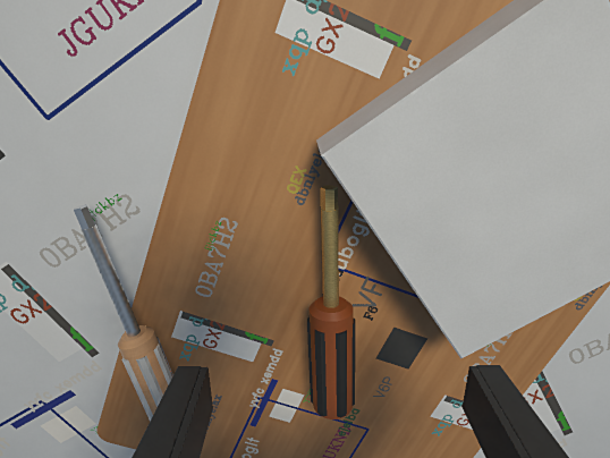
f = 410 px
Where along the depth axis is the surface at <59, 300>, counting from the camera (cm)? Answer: About 21.6 cm.
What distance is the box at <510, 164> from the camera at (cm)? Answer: It's 15.7 cm away.
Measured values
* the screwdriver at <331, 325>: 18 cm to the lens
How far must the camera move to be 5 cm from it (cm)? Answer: That comes to 13 cm.
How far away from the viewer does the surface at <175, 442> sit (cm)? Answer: Depth: 9.3 cm.
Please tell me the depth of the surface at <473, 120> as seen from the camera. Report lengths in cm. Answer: The depth is 13.7 cm.
